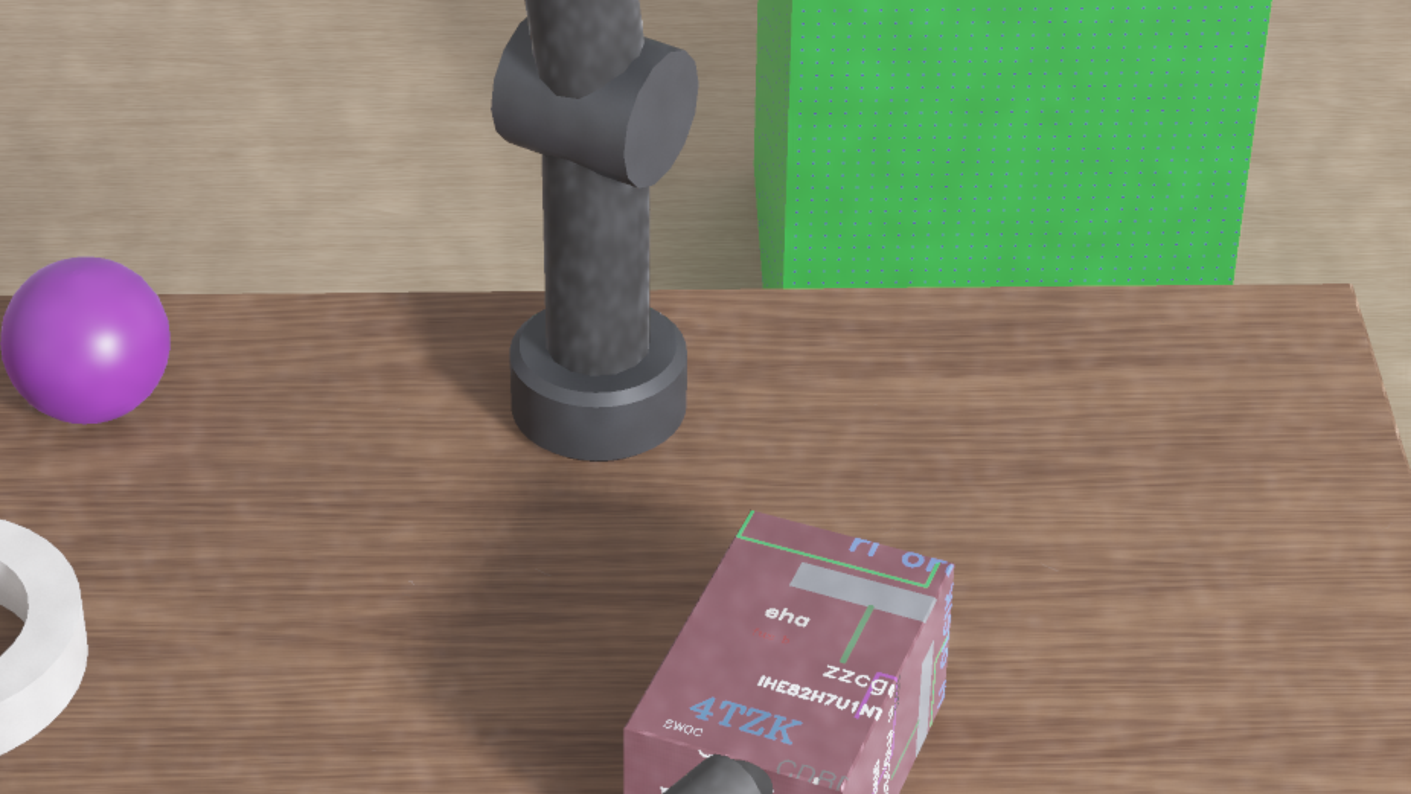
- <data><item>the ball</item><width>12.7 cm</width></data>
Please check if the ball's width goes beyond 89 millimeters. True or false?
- True.
